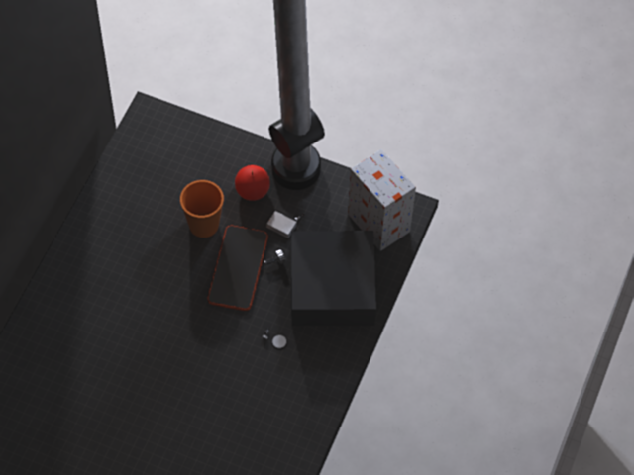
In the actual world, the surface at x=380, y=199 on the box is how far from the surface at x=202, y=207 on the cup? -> Straight line: 0.34 m.
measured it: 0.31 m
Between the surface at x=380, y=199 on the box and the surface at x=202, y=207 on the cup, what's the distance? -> I get 0.31 m.
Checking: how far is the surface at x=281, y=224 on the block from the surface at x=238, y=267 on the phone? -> 0.1 m
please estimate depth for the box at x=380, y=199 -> That's 2.58 m.
